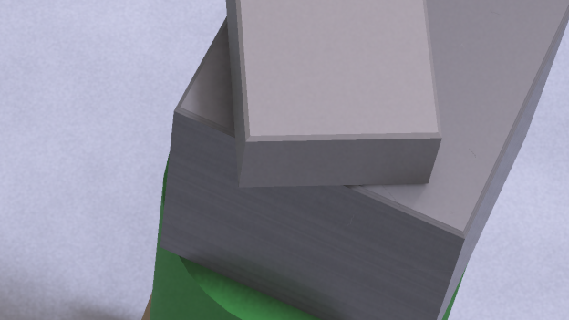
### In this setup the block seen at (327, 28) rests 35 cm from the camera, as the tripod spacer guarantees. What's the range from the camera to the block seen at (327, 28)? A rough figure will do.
35 cm.

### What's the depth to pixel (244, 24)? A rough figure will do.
35 cm.

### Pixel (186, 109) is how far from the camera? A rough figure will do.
36 cm.

